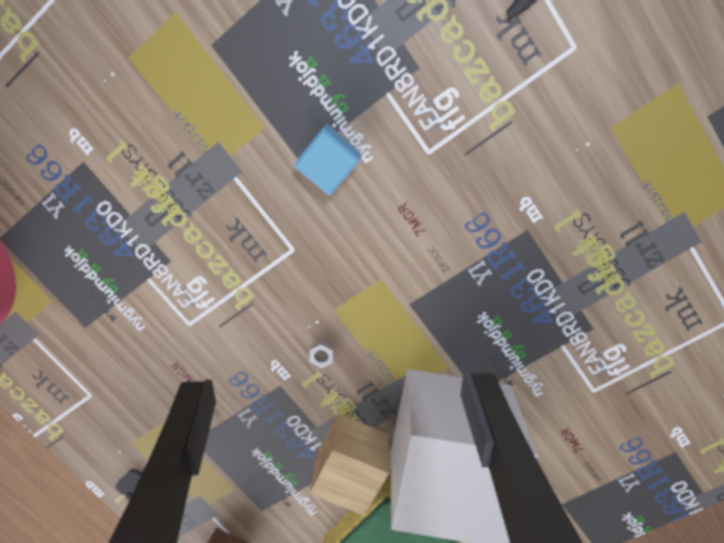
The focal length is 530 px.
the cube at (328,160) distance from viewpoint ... 243 millimetres
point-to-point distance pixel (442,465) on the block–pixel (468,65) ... 186 millimetres
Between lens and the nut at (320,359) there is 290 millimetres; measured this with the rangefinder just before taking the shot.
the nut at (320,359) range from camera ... 290 millimetres
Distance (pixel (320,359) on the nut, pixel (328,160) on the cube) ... 112 millimetres
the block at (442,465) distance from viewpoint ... 245 millimetres
